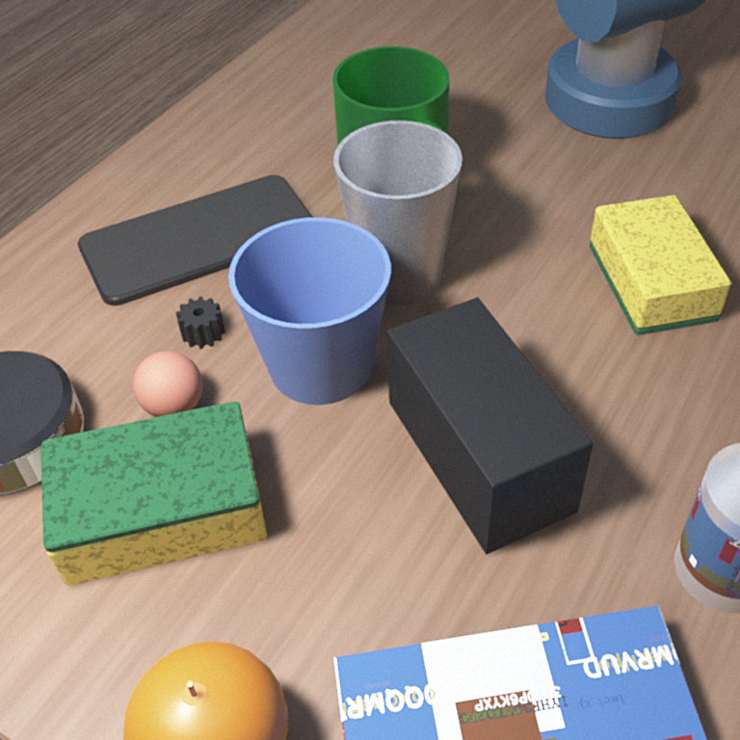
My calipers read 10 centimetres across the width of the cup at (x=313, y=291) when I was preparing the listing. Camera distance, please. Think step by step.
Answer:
True size ≈ 10.0 cm (your figure)
Endpoints: (252, 337), (389, 275)
Size in pixels = √((389 - 252)² + (337 - 275)²) = 150 px
Focal length ≈ 970 px
Distance from the camera = focal length × true size / size in pixels = 970 × 10.0 / 150 = 64.7 cm
